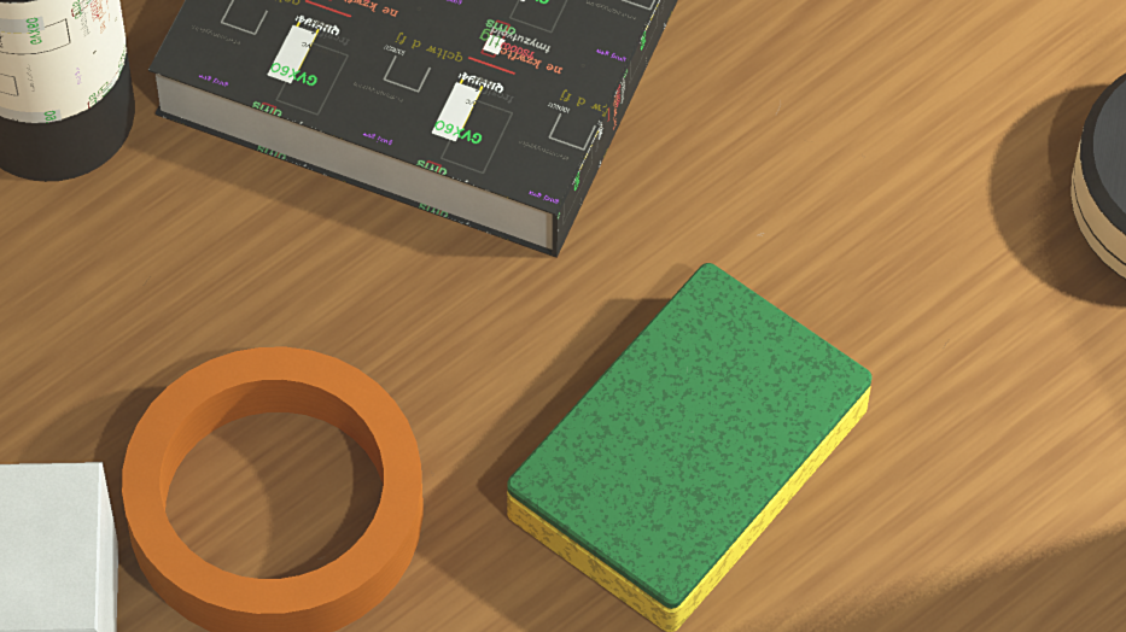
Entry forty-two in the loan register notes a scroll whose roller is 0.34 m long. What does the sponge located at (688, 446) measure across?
0.08 m
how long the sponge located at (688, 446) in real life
0.12 m
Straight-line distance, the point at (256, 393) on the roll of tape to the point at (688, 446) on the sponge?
0.15 m
